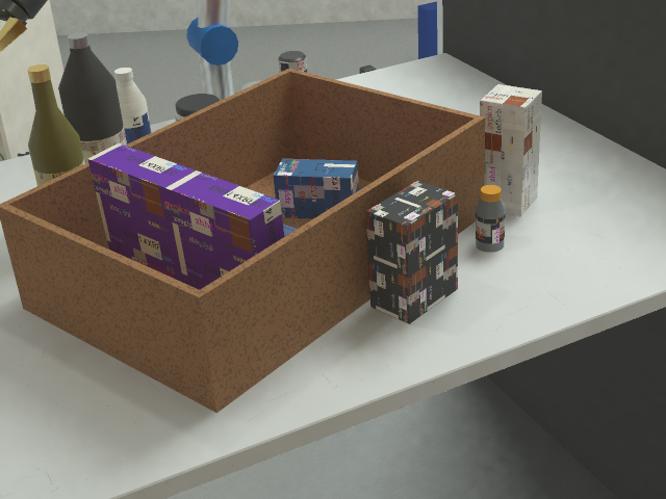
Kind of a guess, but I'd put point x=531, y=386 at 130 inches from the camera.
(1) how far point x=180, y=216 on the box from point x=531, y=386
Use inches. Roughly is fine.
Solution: 49
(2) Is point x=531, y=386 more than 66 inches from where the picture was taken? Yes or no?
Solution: Yes
